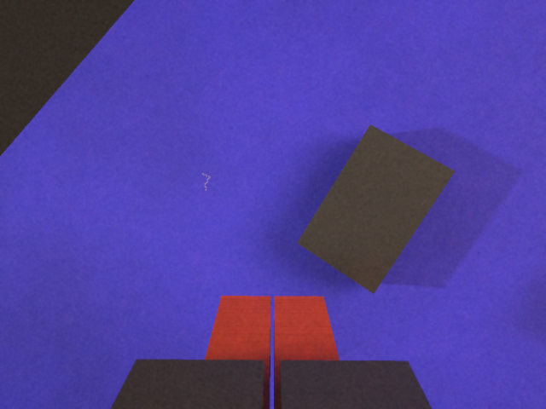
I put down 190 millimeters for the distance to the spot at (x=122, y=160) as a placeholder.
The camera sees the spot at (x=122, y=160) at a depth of 215 millimeters.
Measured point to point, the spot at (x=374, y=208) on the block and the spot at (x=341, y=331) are 59 millimeters apart.
